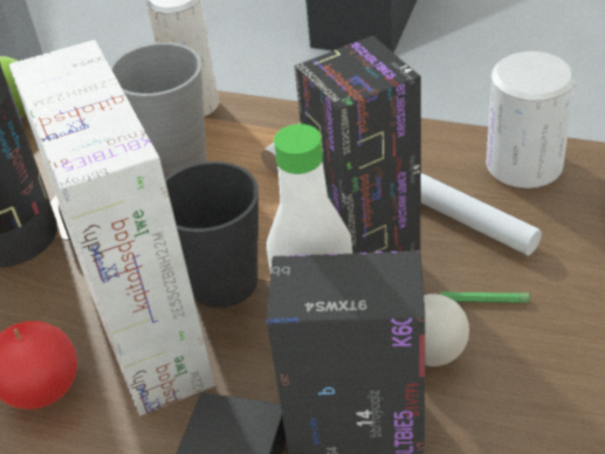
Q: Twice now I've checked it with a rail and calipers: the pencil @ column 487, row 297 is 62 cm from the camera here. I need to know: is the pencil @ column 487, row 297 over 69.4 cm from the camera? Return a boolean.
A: False
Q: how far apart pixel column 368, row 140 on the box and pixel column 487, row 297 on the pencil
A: Approx. 14.2 cm.
